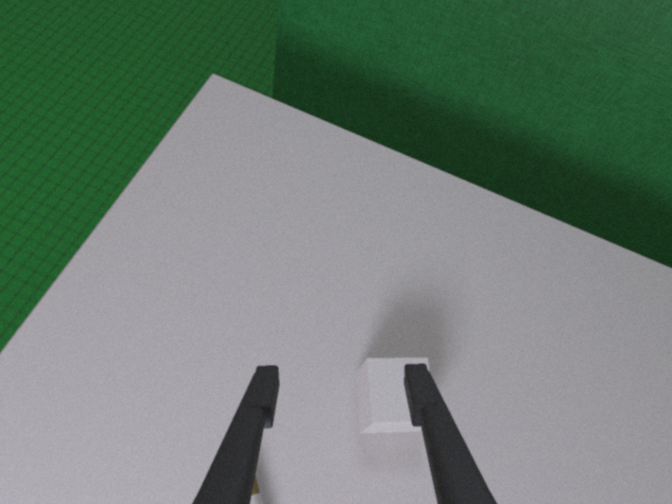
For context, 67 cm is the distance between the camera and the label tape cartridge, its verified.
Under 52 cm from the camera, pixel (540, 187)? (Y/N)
N
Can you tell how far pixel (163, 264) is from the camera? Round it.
around 42 cm
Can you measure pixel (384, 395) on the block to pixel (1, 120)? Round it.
around 148 cm
